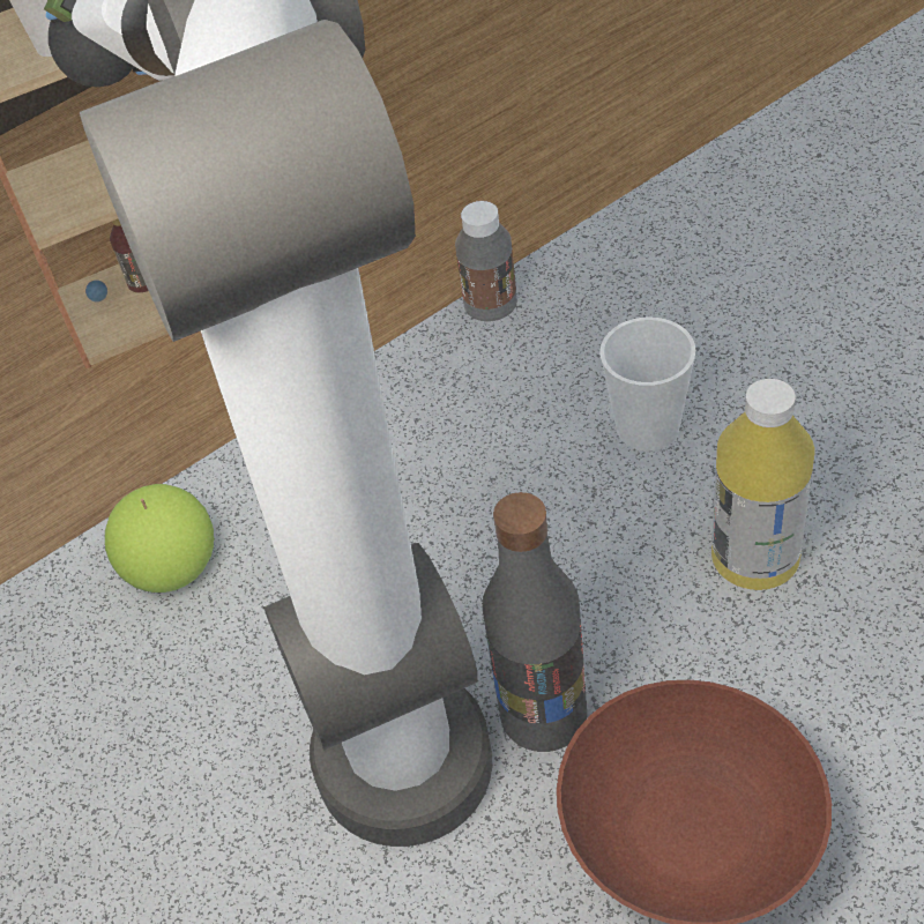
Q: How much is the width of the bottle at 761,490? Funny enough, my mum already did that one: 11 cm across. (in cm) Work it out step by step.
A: True size = 11.0 cm (given)
Answer: 11.0 cm
